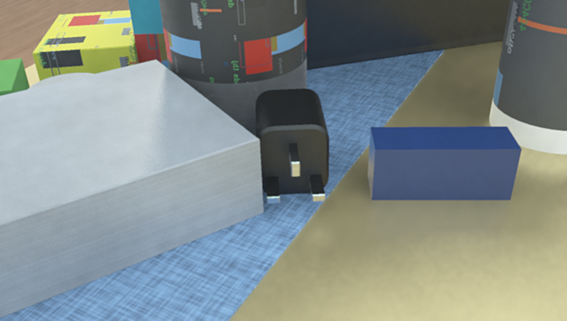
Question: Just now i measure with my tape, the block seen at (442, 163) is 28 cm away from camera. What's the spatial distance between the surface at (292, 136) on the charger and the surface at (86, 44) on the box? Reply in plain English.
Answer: Straight line: 22 cm.

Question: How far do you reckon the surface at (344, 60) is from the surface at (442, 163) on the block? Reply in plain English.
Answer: It comes to 18.8 cm.

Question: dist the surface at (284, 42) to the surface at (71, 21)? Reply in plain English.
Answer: It comes to 23.3 cm.

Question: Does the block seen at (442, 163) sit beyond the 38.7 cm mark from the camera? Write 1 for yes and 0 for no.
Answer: 0

